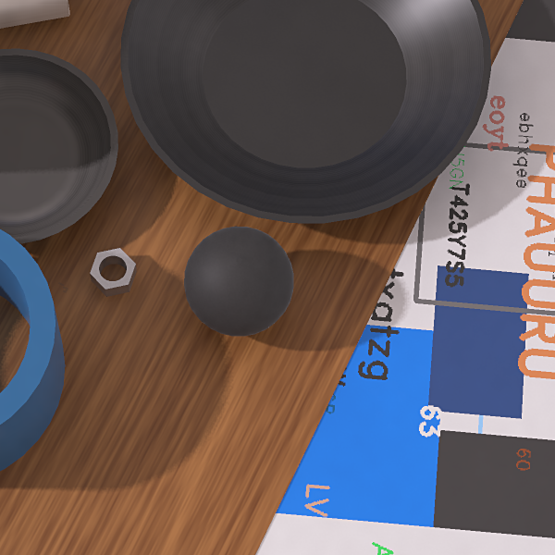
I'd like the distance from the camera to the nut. 0.865m
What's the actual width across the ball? 0.042m
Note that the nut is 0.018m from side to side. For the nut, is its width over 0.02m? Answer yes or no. No
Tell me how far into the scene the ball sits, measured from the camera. 0.83m
